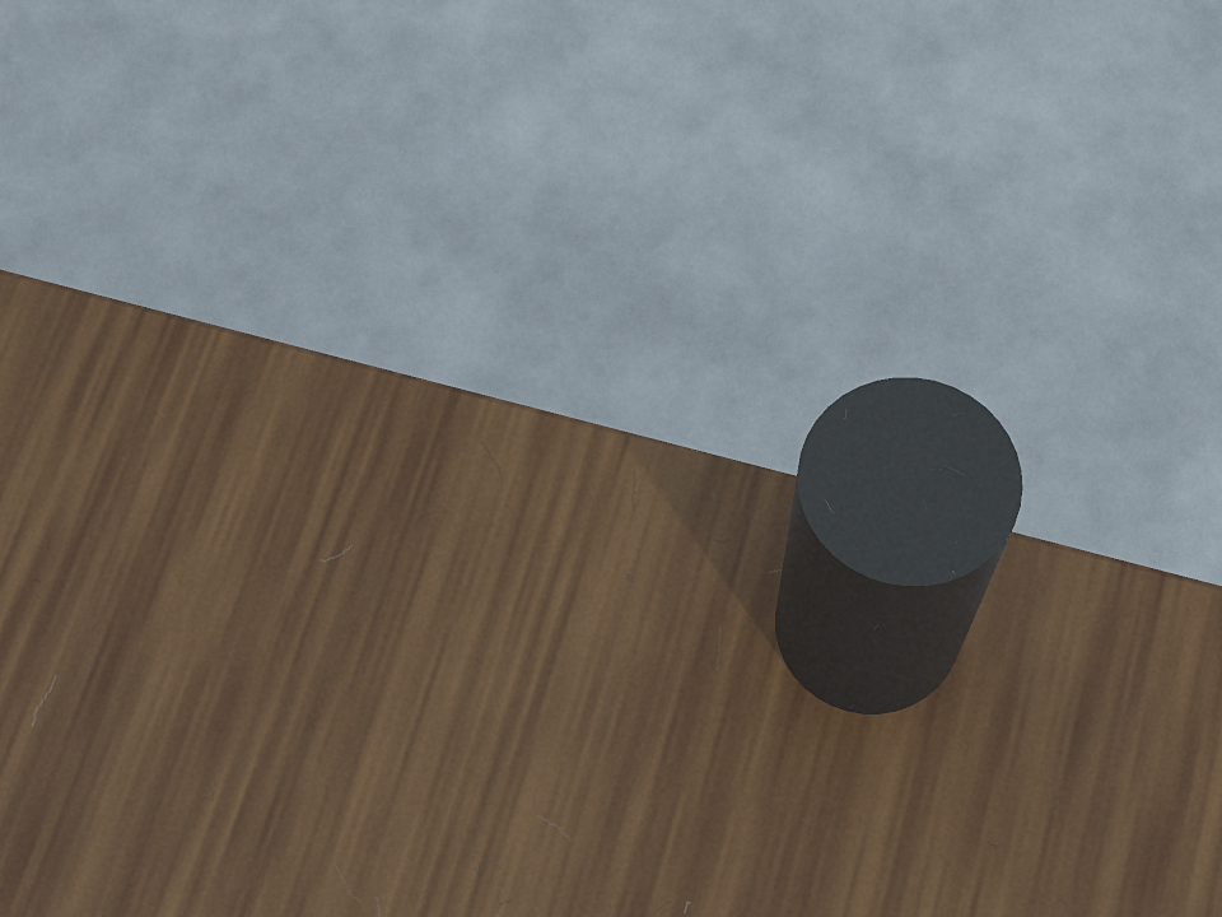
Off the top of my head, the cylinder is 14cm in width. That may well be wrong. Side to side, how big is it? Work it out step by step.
Distance ≈ 41.2 cm
Opposite edges: (787, 528), (997, 563)
Size in pixels = √((997 - 787)² + (563 - 528)²) = 213 px
Focal length ≈ 2200 px
True size = distance × size in pixels / focal length = 41.2 × 213 / 2200 = 4.0 cm
